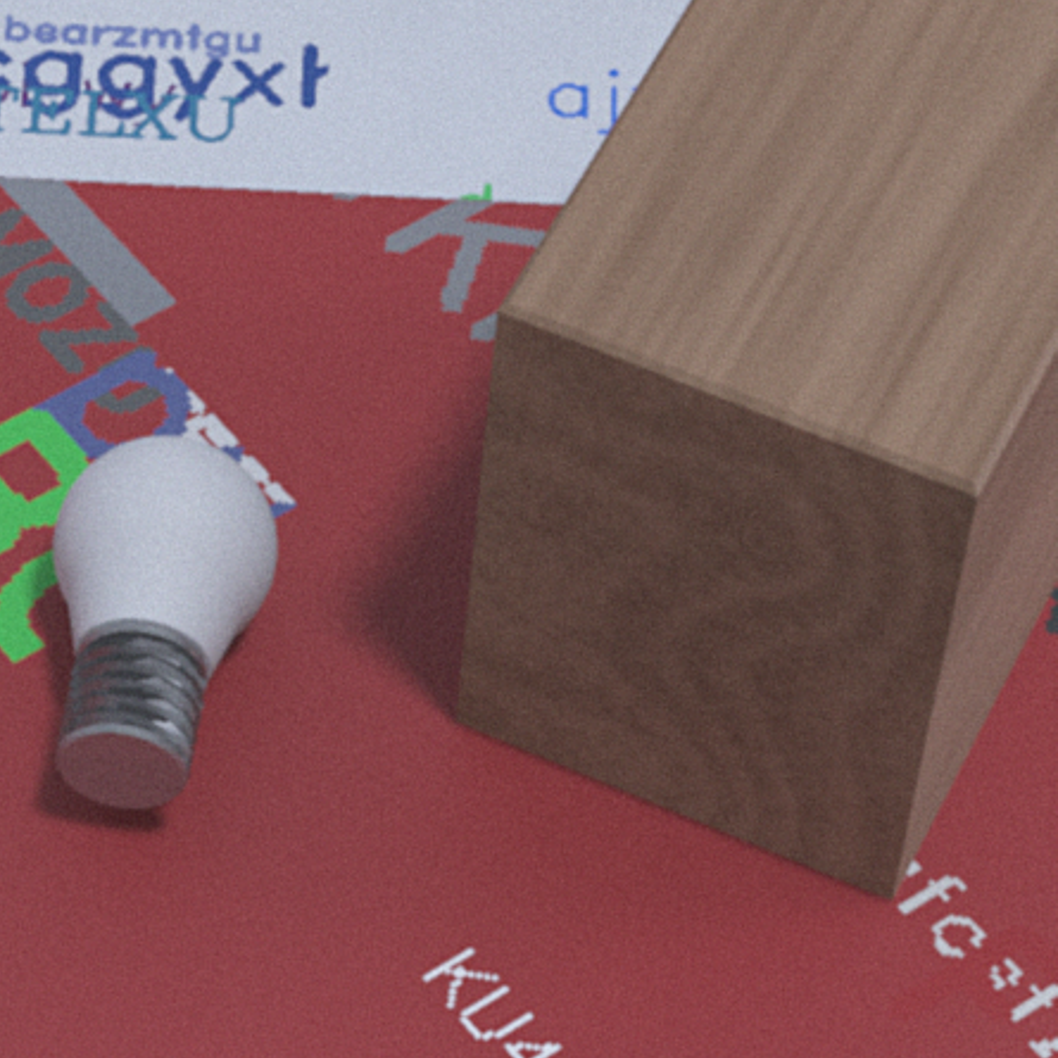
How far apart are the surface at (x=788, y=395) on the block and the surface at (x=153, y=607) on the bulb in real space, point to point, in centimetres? 8
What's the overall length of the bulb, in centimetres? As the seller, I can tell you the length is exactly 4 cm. 4
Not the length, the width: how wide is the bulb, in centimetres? 2
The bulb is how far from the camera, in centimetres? 58
